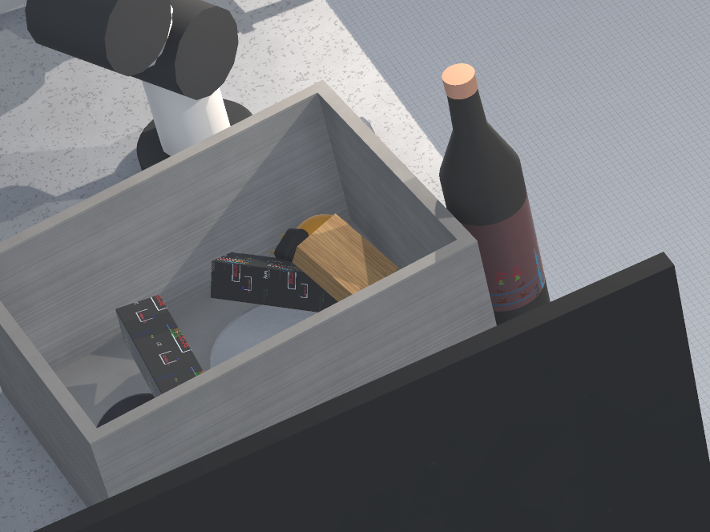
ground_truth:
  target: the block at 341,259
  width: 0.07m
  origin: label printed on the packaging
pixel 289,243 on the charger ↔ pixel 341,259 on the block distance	0.1m
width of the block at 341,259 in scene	0.07m
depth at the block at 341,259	3.16m
